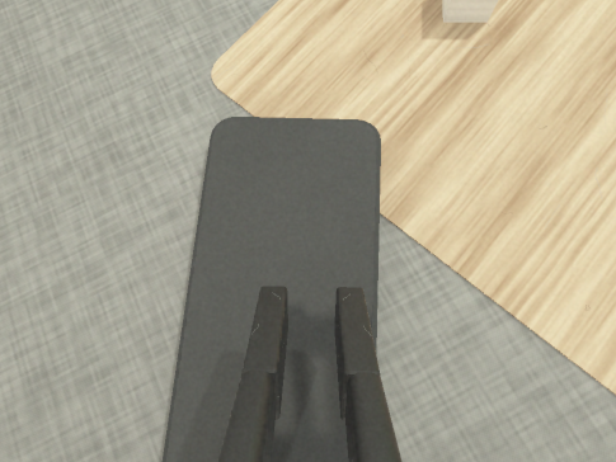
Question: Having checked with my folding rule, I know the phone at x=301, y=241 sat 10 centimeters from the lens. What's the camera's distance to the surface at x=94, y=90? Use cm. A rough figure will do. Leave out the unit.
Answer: 13

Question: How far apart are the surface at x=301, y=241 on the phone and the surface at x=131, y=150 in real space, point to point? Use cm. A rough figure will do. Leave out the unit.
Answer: 7

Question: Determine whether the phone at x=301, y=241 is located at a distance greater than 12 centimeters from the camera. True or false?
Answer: false

